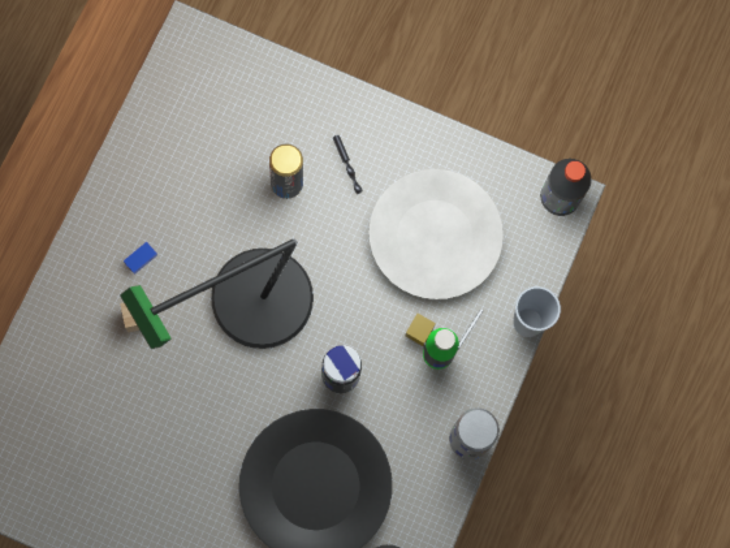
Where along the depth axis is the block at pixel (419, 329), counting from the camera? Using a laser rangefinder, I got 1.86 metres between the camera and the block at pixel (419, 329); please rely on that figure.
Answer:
1.86 metres
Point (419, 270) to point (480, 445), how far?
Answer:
0.25 metres
